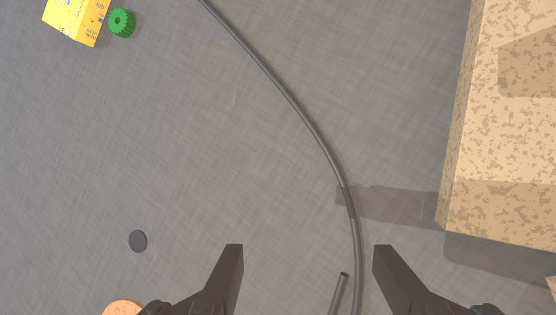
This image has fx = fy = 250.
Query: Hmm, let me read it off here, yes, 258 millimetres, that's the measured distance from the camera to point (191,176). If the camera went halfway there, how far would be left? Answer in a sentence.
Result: That would be 129 millimetres.
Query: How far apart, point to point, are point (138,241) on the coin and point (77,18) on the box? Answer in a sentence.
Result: Measured in 3D, the distance from point (138,241) on the coin to point (77,18) on the box is 259 millimetres.
